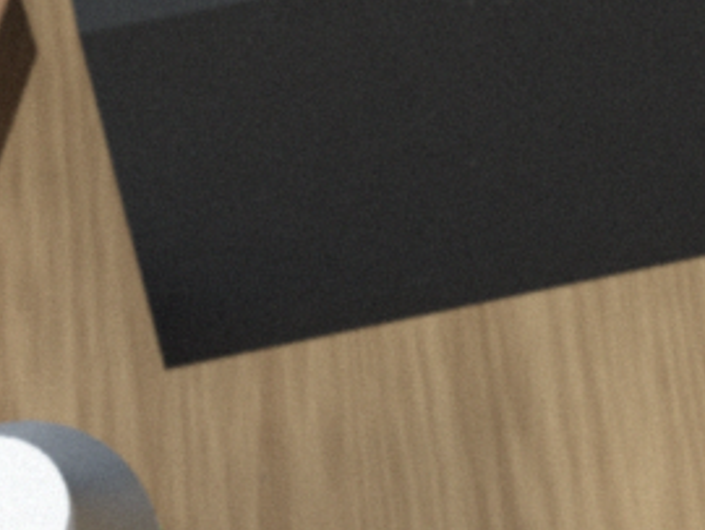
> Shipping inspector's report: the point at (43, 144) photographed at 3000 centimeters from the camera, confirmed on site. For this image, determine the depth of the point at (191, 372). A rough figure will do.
58 centimeters
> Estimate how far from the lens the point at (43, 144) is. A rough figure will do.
Roughly 60 centimeters. The 3000 centimeters figure must have the wrong number or unit.
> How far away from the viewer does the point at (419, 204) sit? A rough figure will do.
50 centimeters
